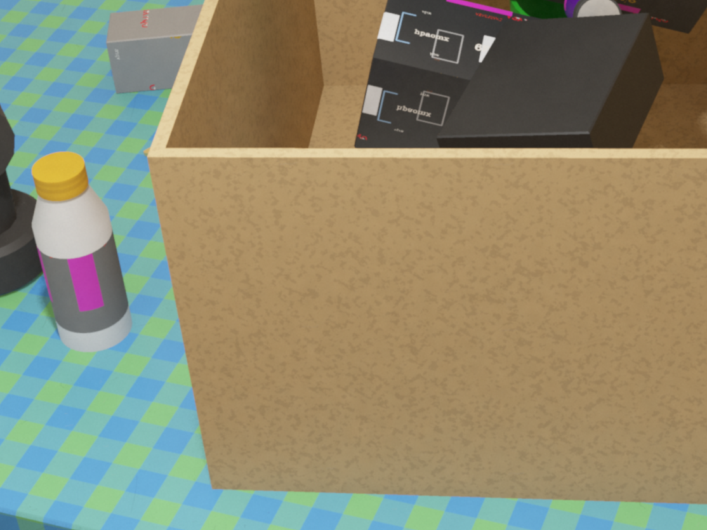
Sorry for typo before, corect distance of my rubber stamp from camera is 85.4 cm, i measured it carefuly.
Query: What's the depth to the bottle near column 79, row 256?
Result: 100 cm.
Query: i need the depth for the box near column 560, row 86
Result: 87.3 cm.
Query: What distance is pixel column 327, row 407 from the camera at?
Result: 89.7 cm.
